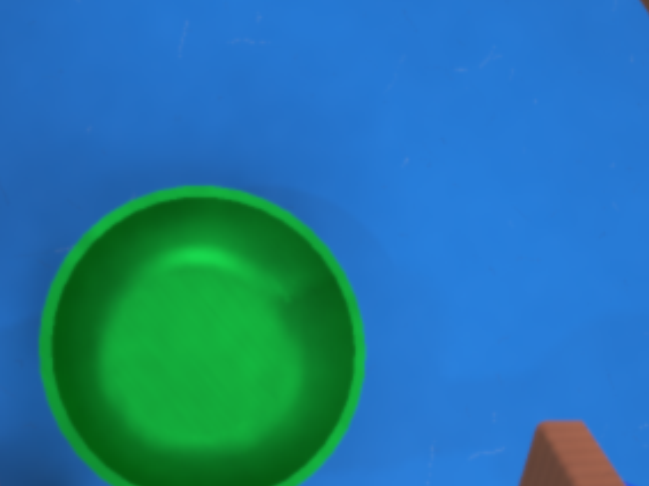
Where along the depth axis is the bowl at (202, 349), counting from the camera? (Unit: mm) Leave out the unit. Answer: 164
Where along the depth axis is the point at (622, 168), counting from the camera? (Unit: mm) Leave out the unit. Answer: 249
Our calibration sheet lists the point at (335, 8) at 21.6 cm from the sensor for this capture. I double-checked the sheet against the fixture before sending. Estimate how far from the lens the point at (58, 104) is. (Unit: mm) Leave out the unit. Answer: 172
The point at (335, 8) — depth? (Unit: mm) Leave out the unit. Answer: 216
